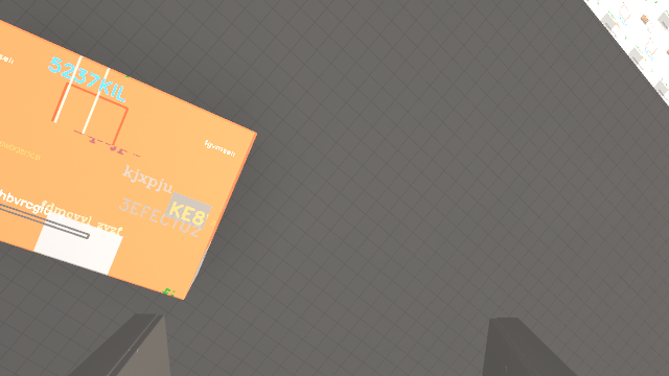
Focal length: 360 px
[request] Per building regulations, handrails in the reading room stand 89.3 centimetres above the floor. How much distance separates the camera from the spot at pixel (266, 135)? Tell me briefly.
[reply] Somewhere near 20 centimetres.
